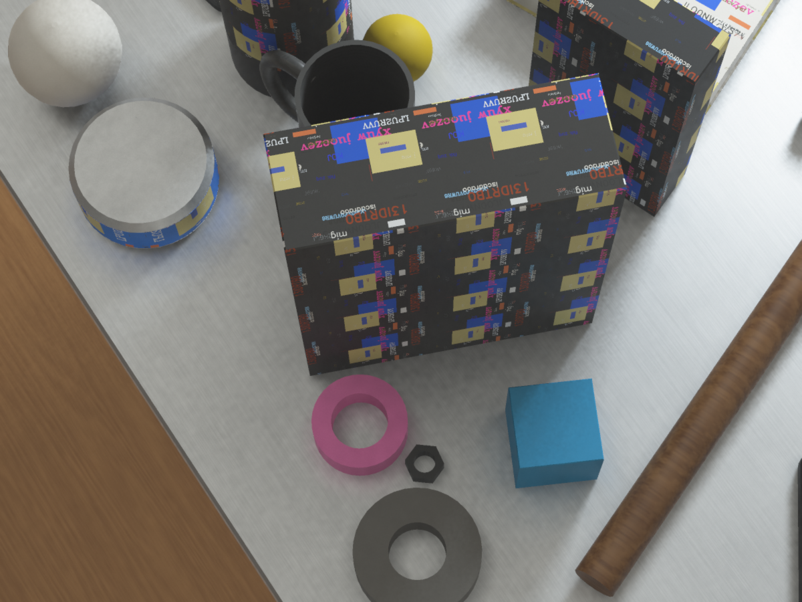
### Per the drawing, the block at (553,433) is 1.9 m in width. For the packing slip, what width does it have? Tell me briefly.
I think there's been a mix-up: it looks like 1.9 inches, not 1.9 m.

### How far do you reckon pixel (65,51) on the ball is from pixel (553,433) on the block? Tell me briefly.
Roughly 14 inches.

